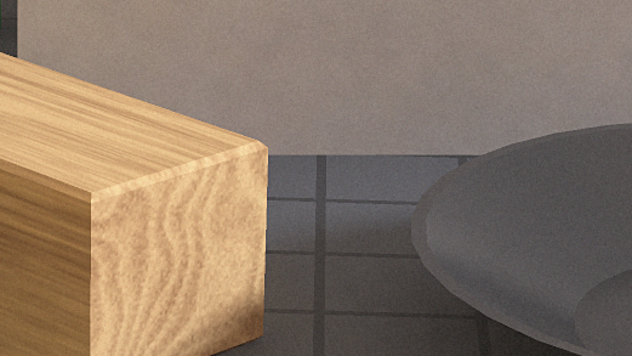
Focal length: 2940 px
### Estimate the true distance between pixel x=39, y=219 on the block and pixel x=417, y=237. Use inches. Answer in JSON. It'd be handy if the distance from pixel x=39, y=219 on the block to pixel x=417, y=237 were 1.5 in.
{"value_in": 3}

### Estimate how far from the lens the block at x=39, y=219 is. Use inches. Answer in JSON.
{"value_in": 21.5}

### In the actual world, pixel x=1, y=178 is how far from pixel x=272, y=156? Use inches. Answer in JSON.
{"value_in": 5.6}

